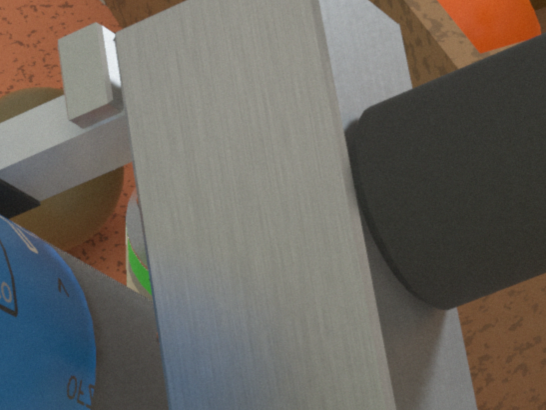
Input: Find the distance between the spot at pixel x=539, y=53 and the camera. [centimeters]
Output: 59 centimetres
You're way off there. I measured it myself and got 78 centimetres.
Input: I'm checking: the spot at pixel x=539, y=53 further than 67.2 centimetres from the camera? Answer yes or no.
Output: yes
